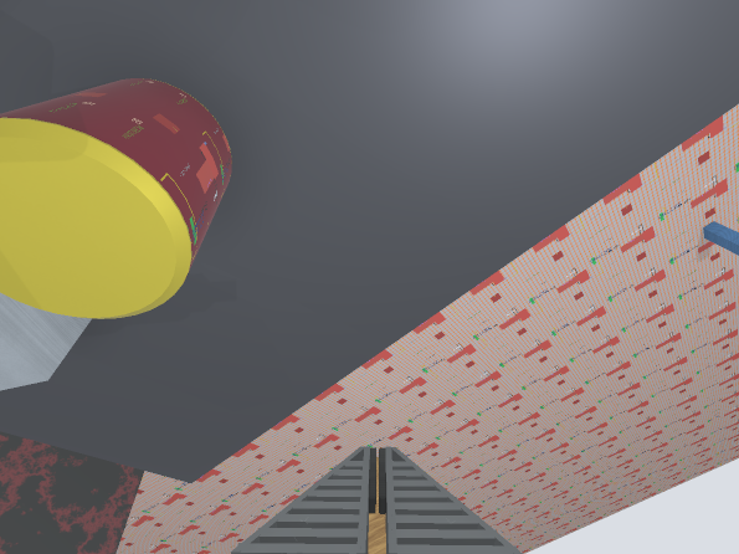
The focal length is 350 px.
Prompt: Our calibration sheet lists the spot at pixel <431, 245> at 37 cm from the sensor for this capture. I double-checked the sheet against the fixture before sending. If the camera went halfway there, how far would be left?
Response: 18.5 cm

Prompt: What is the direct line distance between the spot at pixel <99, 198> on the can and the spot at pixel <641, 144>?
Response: 44.2 cm

